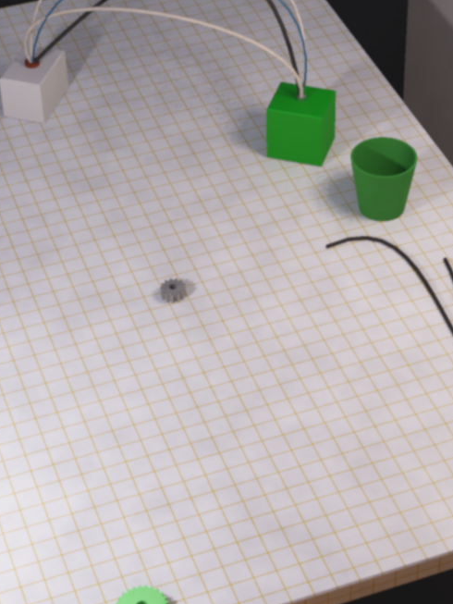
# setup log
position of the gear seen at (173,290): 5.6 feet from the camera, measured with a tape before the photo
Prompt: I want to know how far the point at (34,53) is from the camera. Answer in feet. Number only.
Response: 6.3

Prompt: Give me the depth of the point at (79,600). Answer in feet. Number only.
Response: 4.7

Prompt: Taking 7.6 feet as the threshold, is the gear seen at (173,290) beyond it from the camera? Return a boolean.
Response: false

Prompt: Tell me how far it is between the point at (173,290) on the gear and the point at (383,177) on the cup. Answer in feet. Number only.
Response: 0.8

